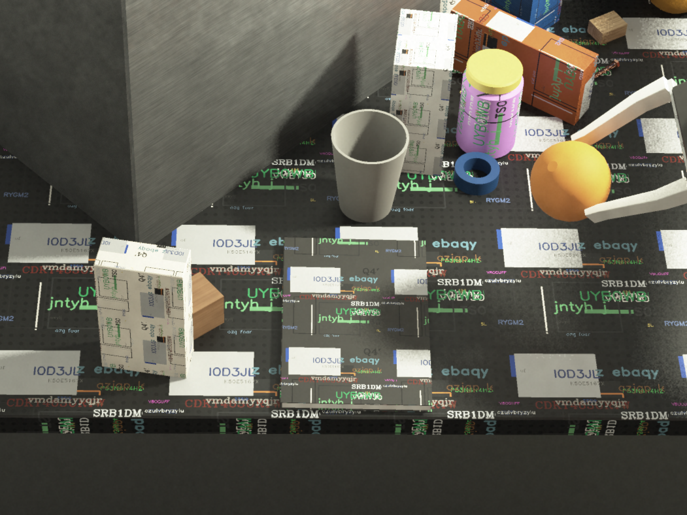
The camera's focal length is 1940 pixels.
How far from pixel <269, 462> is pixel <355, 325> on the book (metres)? 0.85
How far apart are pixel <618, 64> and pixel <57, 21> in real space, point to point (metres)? 0.74
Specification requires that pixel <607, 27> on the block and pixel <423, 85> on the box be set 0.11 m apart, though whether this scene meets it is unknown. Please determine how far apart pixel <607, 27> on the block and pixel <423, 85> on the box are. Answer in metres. 0.37
